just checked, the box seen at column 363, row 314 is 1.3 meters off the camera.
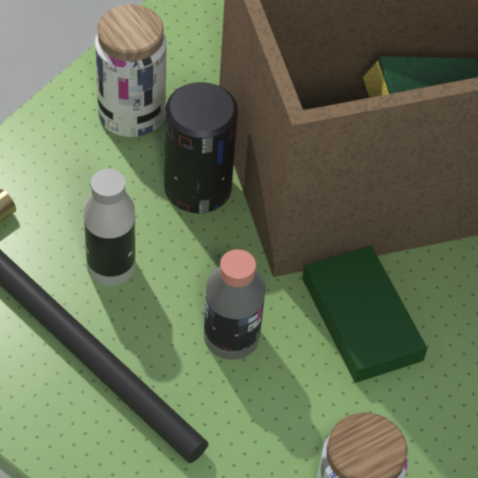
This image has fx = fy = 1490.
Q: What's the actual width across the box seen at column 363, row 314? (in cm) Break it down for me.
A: Distance from the camera = 130.0 cm, as given
Edges: (328, 331), (397, 296)
Size in pixels = √((397 - 328)² + (331 - 296)²) = 77 px
Physical size = distance from the camera × size in pixels / focal length = 130.0 × 77 / 1490 = 6.7 cm
